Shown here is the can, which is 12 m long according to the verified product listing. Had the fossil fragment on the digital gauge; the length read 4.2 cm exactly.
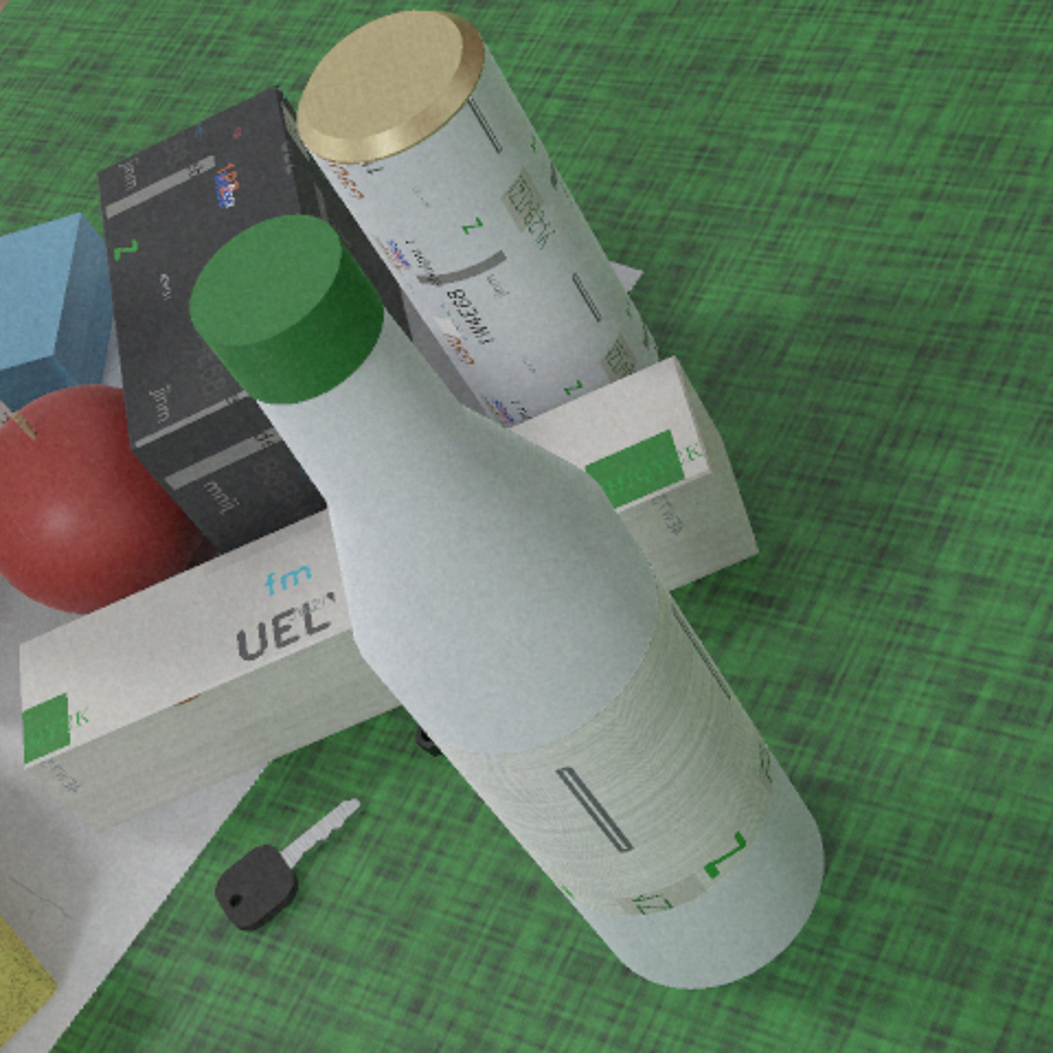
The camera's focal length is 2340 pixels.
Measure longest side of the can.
Roughly 11.9 cm. The 12 m figure must have the wrong number or unit.
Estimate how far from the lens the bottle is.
45.6 cm
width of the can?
5.1 cm
